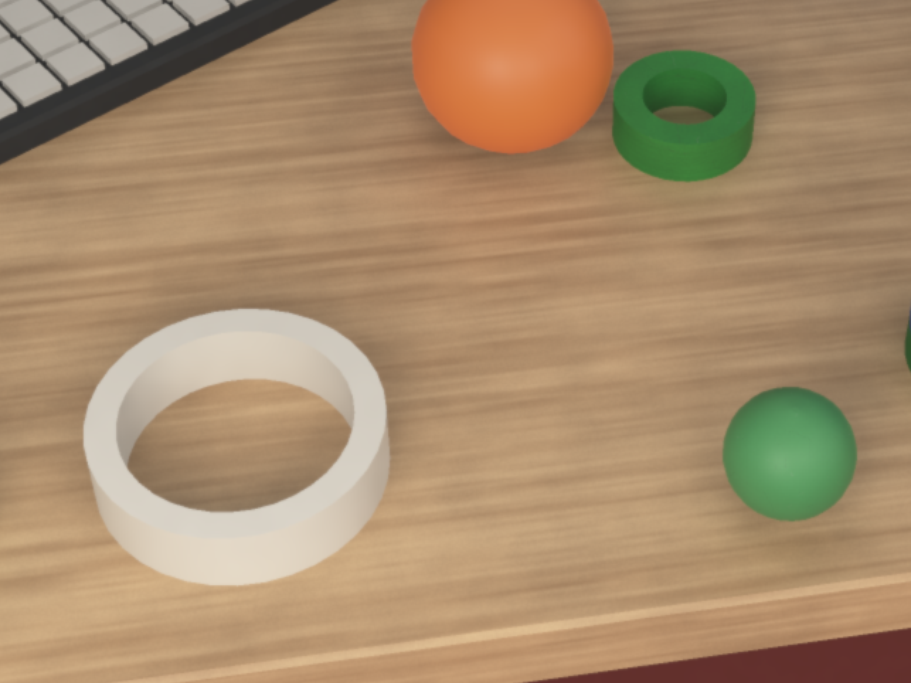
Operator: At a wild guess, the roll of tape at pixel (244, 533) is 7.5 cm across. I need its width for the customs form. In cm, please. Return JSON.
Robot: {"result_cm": 9.4}
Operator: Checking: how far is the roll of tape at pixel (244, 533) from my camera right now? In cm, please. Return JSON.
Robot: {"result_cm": 66.1}
